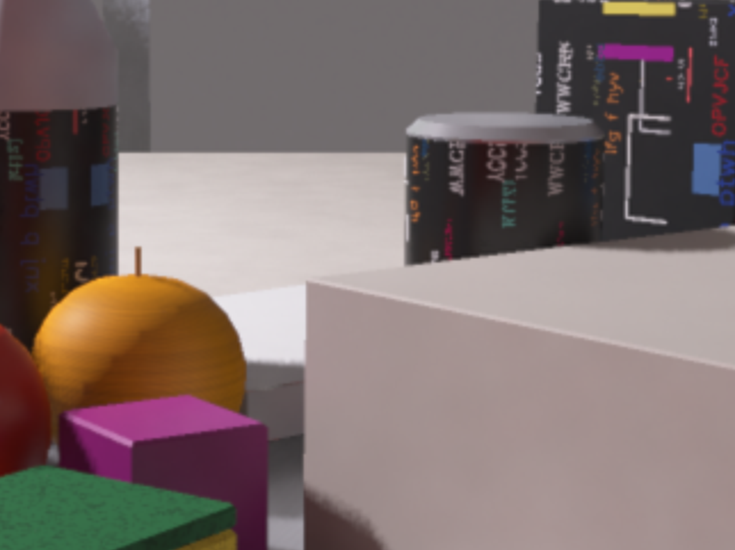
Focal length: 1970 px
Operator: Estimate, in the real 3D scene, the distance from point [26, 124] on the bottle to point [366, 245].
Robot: Approximately 54.6 centimetres.
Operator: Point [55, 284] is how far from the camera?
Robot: Approximately 71.1 centimetres.
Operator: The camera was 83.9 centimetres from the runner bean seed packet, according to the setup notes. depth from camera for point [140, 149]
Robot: Approximately 223.4 centimetres.
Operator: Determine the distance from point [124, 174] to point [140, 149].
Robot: Approximately 63.2 centimetres.
